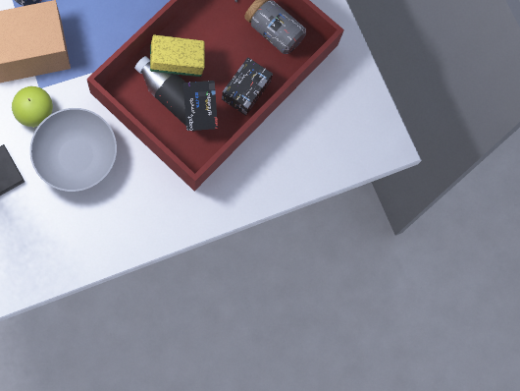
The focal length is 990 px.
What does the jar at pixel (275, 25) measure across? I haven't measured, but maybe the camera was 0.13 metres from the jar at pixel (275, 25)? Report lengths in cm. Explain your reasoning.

Depth: about 177.3 cm
Edge pixels: (264, 36), (286, 12)
Size in pixels = sqrt((286 - 264)^2 + (36 - 12)^2) = 33 px
Actual size = depth * size in pixels / focal length = 177.3 * 33 / 990 = 5.9 cm
